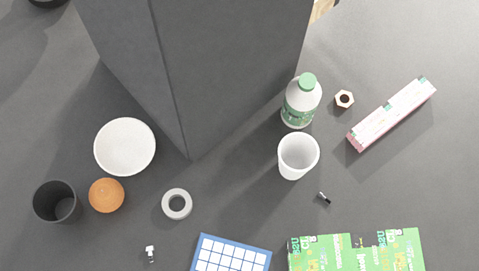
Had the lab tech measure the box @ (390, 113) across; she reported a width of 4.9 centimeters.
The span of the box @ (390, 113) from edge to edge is 4.9 centimeters.
